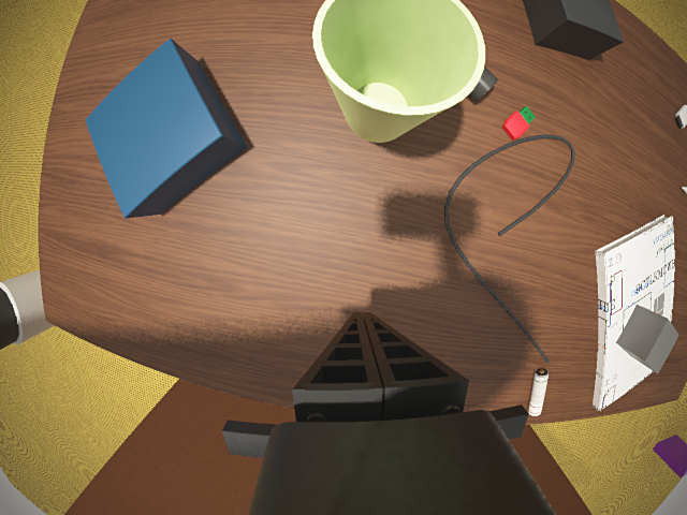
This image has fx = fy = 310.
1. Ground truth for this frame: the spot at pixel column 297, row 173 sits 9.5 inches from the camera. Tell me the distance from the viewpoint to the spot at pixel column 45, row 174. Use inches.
9.5
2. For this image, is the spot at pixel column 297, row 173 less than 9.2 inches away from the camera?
No.
